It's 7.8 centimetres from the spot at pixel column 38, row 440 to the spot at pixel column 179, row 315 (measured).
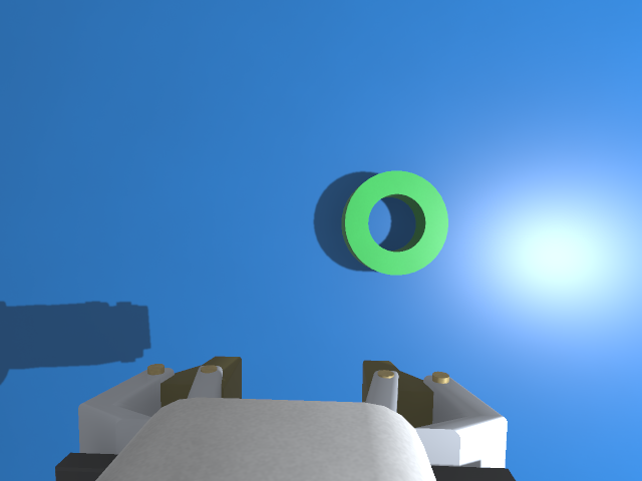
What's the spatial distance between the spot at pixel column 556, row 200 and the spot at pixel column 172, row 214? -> about 16.9 centimetres
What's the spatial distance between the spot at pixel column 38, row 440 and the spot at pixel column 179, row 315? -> 7.8 centimetres
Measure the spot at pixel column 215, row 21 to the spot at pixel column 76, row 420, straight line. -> about 17.9 centimetres
